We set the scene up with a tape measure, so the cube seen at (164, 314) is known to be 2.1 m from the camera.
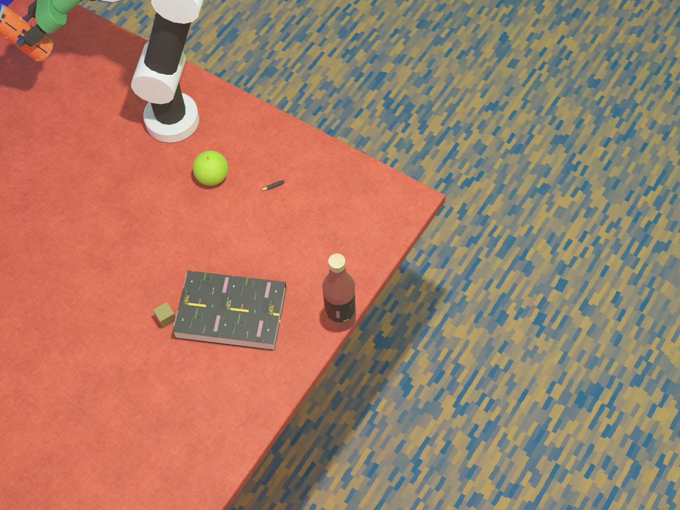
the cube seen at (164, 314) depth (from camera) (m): 2.1
